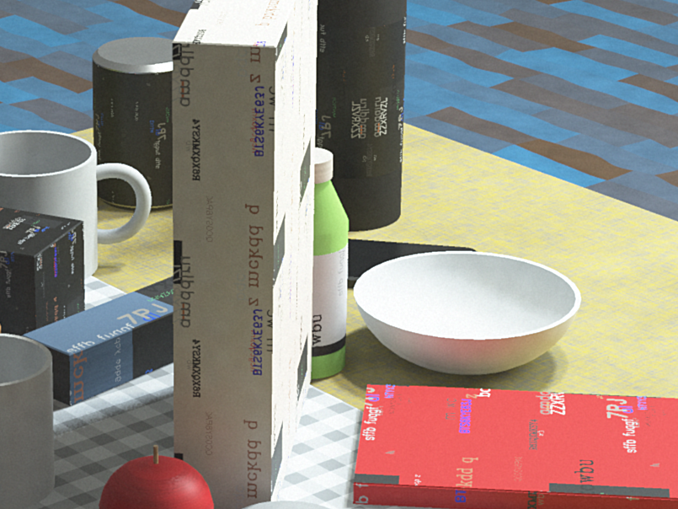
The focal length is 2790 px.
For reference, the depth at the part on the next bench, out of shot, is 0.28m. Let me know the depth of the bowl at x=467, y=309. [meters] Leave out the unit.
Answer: 1.81
